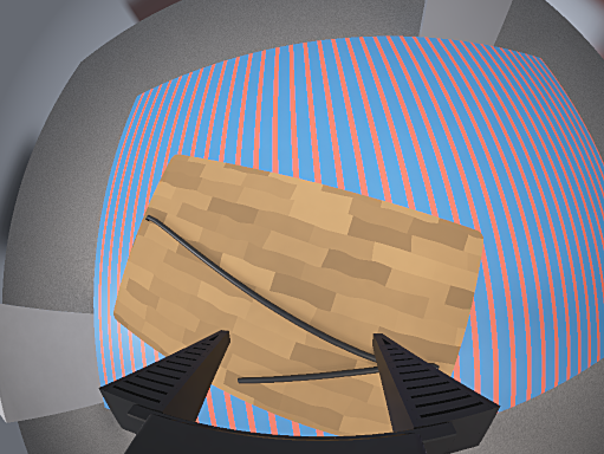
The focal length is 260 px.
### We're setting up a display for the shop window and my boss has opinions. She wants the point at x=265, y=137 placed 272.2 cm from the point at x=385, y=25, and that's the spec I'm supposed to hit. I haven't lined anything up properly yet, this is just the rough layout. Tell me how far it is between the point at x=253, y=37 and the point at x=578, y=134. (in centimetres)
237.5 cm

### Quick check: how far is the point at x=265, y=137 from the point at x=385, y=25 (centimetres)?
219.8 cm

